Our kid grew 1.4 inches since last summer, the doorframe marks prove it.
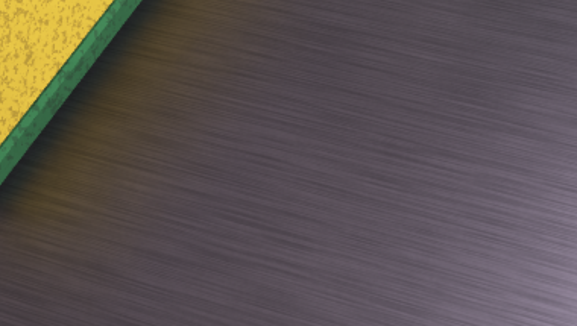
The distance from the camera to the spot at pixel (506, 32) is 6.7 inches.
